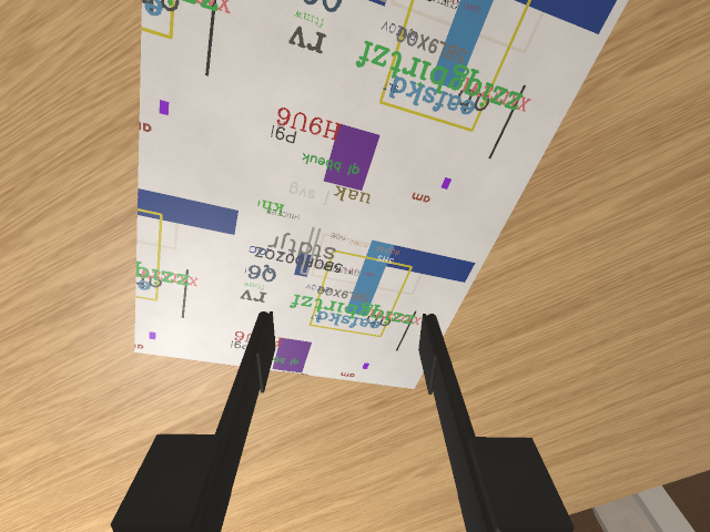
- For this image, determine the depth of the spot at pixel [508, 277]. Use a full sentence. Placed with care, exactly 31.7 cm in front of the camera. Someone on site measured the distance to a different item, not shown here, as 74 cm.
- The range from the camera to the spot at pixel [508, 277] is 31.7 cm.
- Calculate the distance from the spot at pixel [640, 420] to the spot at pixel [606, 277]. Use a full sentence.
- In the real scene, the spot at pixel [640, 420] and the spot at pixel [606, 277] are separated by 23 cm, point to point.
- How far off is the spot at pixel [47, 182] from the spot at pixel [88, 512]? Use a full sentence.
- Between the spot at pixel [88, 512] and the spot at pixel [47, 182], the distance is 39.2 cm.
